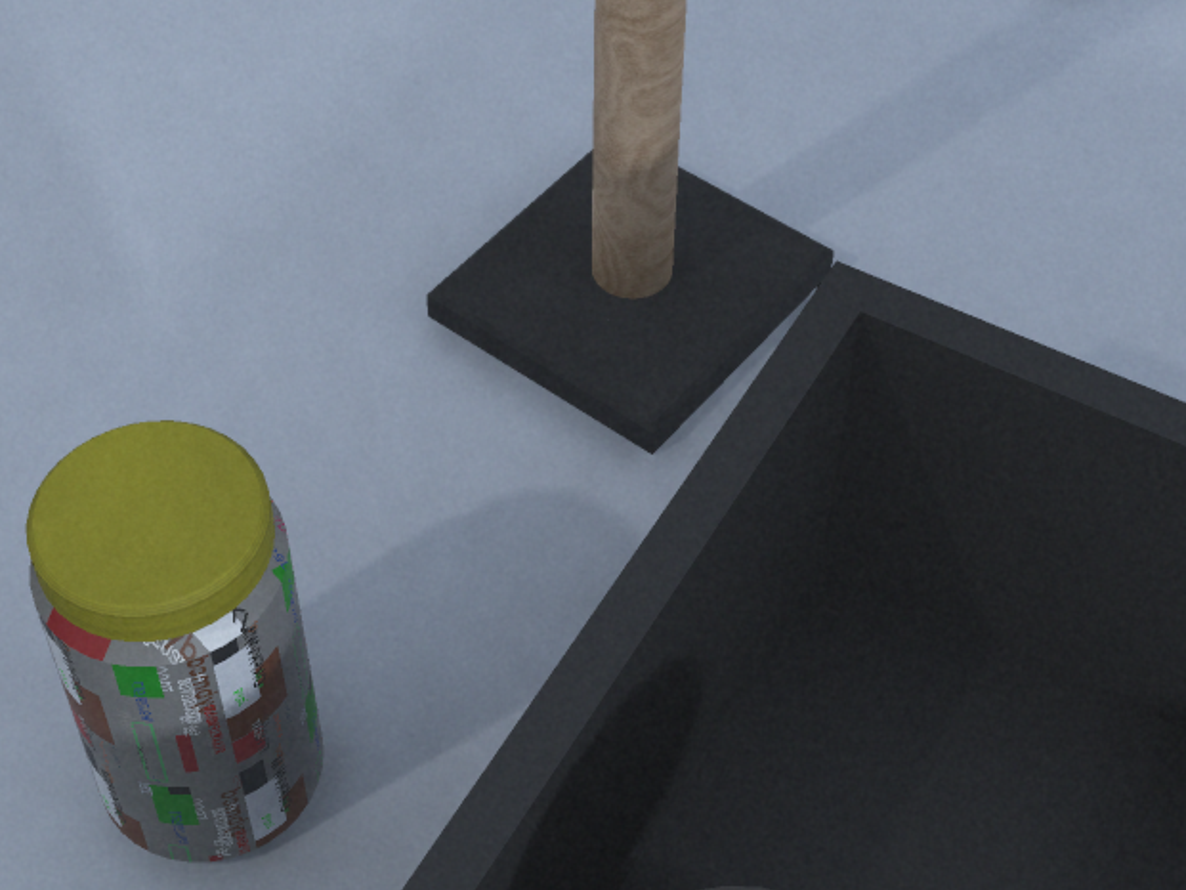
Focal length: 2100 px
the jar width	62 millimetres
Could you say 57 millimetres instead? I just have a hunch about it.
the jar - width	62 millimetres
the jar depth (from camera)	510 millimetres
